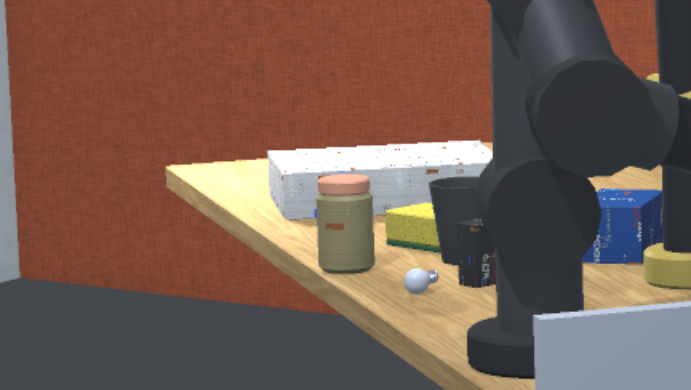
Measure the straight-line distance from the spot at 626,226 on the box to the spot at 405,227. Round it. around 0.3 metres
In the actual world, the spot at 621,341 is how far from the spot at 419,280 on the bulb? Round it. around 0.6 metres
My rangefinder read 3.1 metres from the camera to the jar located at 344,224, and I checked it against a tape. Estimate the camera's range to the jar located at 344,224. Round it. 3.1 metres
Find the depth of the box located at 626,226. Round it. around 3.1 metres
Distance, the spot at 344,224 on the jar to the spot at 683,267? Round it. around 0.3 metres
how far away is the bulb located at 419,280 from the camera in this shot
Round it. around 3 metres
